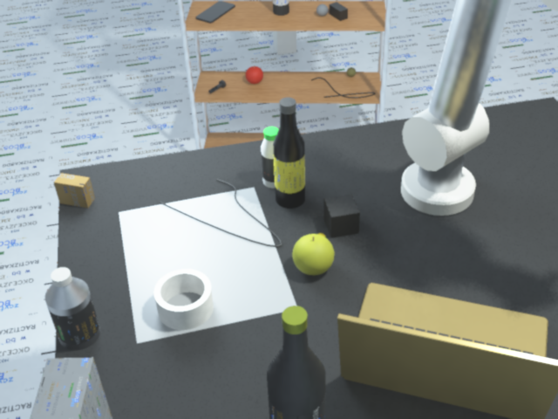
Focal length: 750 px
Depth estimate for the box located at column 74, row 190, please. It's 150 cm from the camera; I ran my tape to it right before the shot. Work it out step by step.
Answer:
Distance = 150.0 cm (your figure)
There's nothing to calculate: the depth is 150.0 cm.
